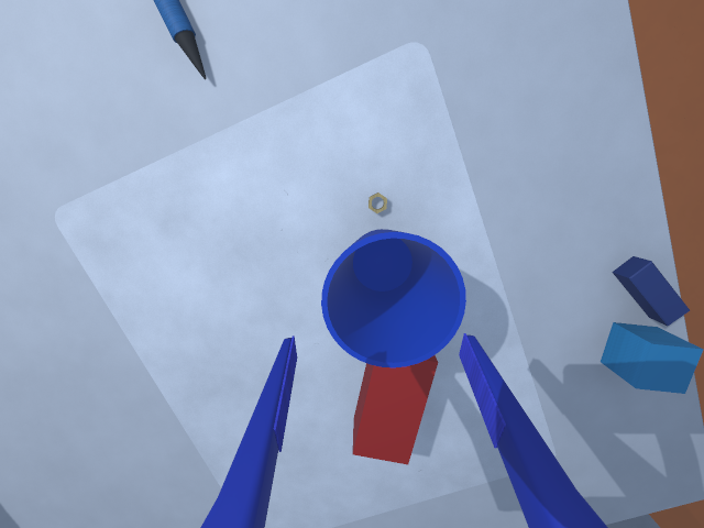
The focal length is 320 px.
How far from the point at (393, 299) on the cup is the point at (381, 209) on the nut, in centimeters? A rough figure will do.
7 cm

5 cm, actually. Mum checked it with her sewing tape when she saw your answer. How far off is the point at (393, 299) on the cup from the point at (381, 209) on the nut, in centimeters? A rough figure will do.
5 cm

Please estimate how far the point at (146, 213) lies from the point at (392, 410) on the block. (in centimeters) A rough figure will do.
18 cm

